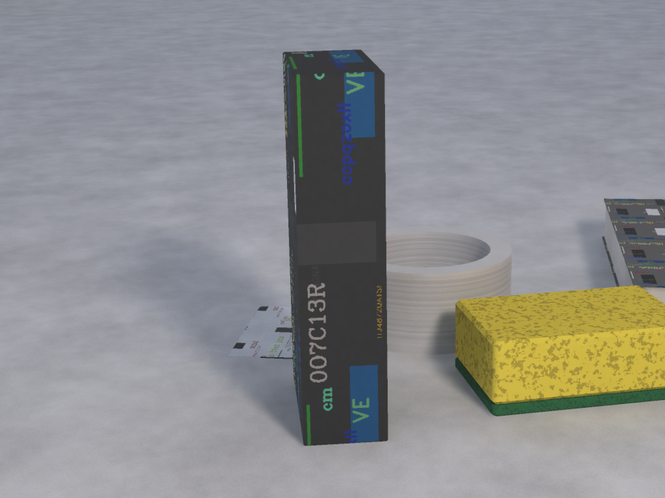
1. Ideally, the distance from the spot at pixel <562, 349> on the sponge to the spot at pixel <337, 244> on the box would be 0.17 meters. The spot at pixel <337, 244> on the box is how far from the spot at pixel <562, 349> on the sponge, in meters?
approximately 0.13 meters
